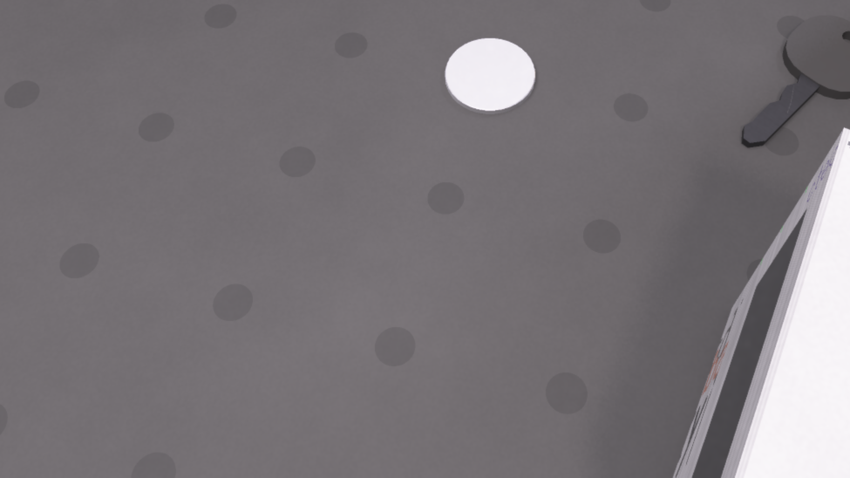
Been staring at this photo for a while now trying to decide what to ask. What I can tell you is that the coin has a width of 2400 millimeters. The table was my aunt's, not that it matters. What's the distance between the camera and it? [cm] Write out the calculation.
2400 millimeters can't be right, so I'll go by the picture.
Real size ≈ 2.1 cm
Opposite edges: (445, 76), (534, 76)
Size in pixels = 534 - 445 = 89 px
Focal length ≈ 880 px
Distance from the camera = focal length * real size / size in pixels = 880 * 2.1 / 89 = 20.8 cm
